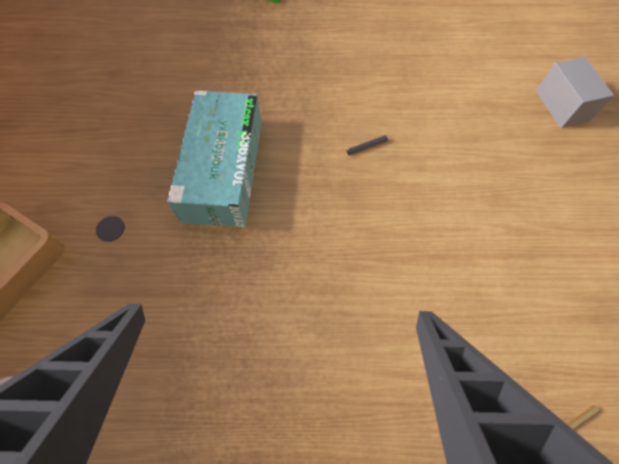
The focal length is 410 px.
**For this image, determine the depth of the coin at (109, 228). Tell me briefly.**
Estimated at 33.9 centimeters.

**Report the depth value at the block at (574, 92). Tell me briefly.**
36.1 centimeters.

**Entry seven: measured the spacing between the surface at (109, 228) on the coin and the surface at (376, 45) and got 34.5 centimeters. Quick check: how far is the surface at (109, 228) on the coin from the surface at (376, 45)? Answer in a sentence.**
It comes to 34.5 centimeters.

